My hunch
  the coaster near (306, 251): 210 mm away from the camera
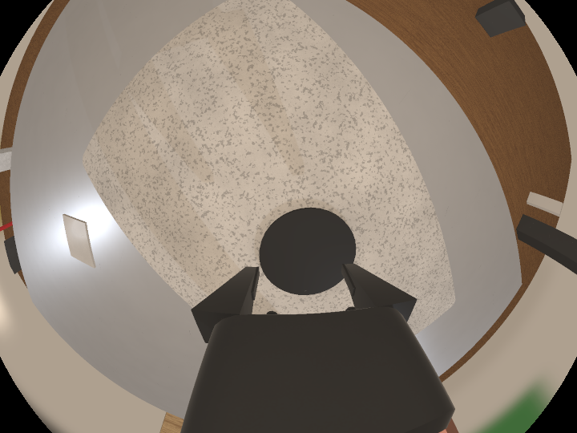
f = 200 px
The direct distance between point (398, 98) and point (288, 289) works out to 209 mm.
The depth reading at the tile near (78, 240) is 164 mm.
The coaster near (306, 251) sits 174 mm from the camera.
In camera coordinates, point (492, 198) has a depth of 171 mm.
